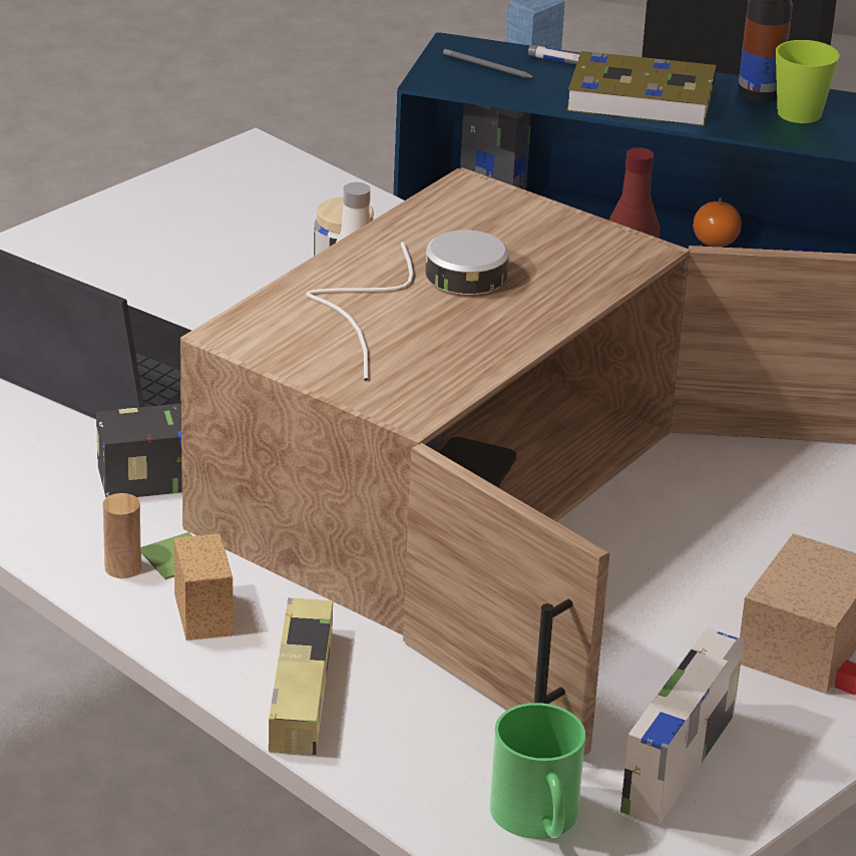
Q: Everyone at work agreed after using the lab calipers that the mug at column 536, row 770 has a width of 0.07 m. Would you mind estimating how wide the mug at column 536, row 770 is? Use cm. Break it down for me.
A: Actual size ≈ 7.0 cm (your figure)
So the width is 7.0 cm.
